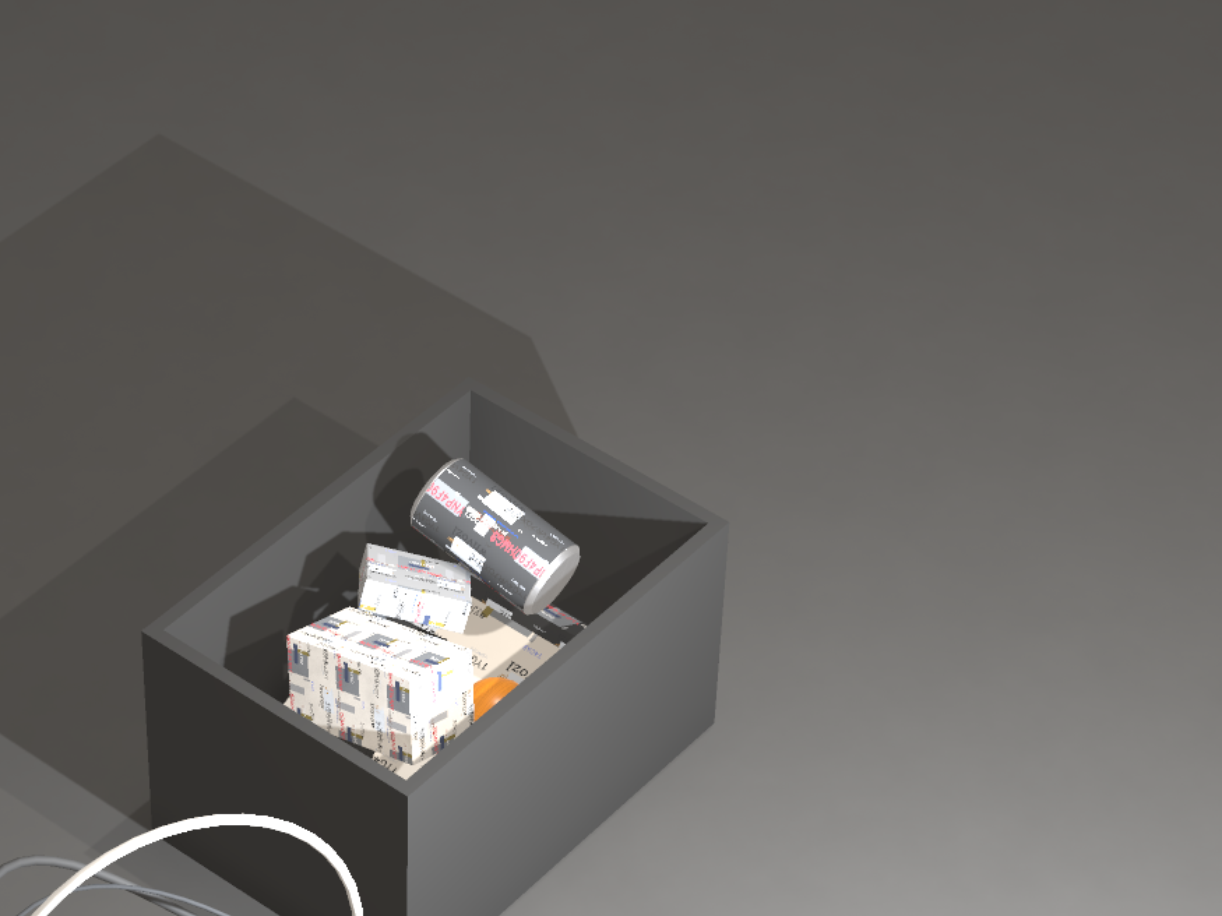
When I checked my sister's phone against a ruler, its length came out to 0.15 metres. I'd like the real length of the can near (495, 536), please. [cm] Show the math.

Distance from the camera ≈ 327.9 cm
Opposite edges: (426, 483), (562, 588)
Span in pixels = √((562 − 426)² + (588 − 483)²) = 172 px
Focal length ≈ 4290 px
True span = distance from the camera × span in pixels ÷ focal length = 327.9 × 172 ÷ 4290 = 13.1 cm
